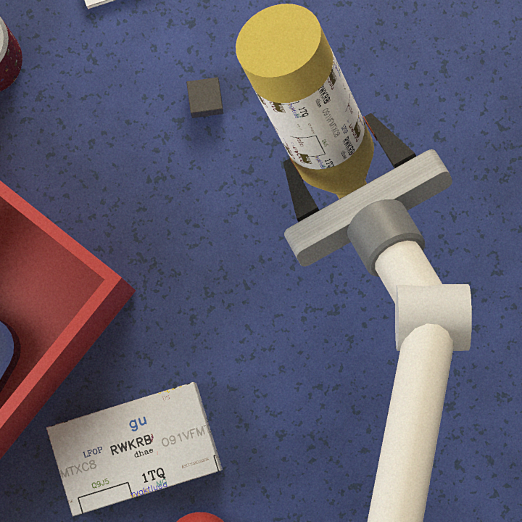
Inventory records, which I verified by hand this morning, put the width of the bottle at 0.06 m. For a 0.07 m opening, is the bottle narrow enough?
Yes.

